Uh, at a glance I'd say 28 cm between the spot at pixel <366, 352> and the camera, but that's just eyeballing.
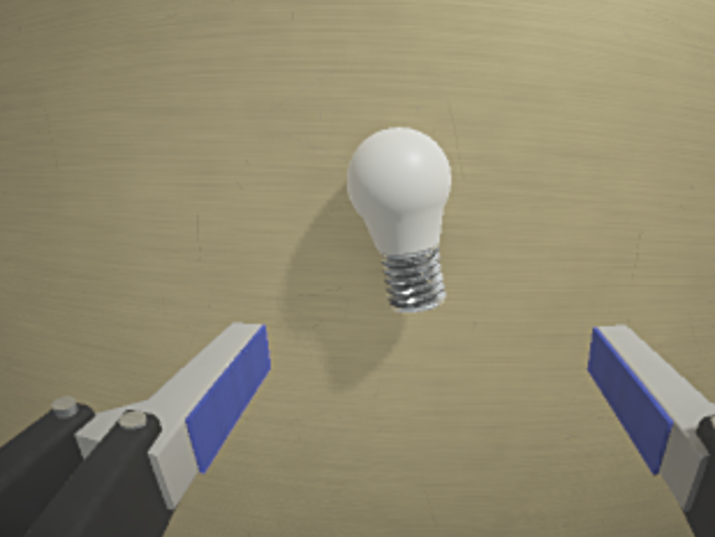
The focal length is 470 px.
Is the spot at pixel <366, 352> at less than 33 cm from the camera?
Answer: yes
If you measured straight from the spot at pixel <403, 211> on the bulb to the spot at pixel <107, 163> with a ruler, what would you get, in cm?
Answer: 16 cm
